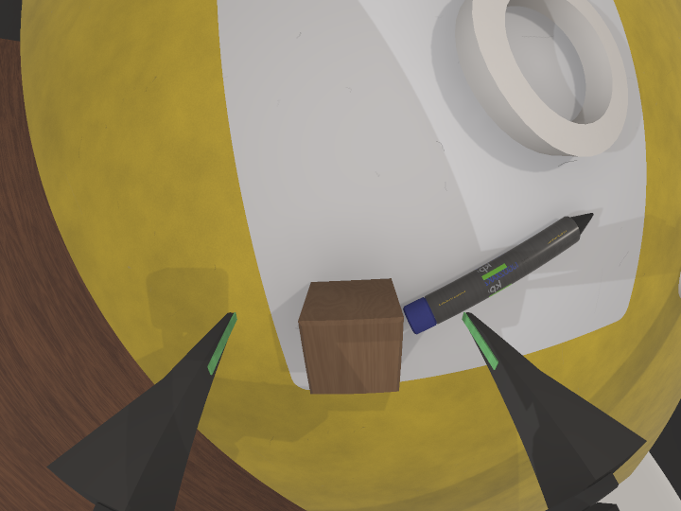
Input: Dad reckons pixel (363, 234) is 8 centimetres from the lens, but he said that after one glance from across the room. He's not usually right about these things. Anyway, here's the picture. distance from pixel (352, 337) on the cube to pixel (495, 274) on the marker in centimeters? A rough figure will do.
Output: approximately 8 centimetres
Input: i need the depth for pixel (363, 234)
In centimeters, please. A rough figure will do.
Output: approximately 14 centimetres
